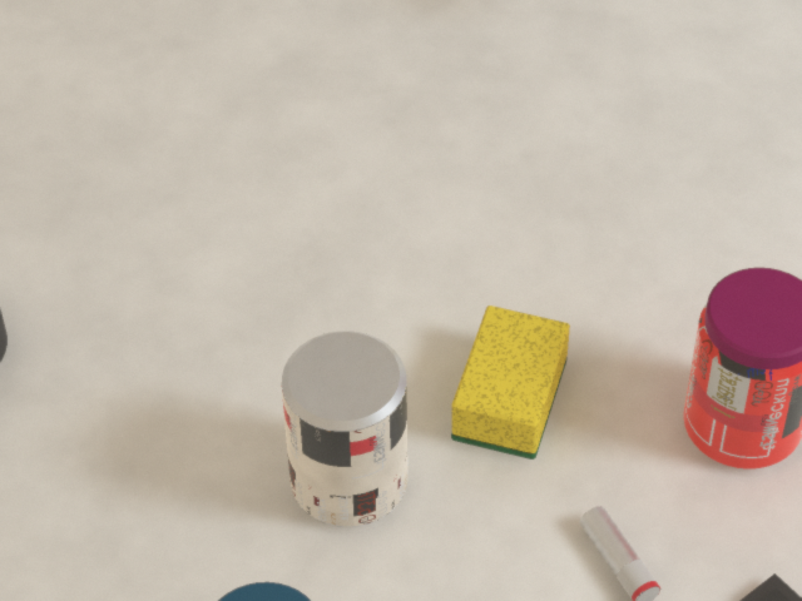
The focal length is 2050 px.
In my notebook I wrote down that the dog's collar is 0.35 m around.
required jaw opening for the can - 0.072 m.
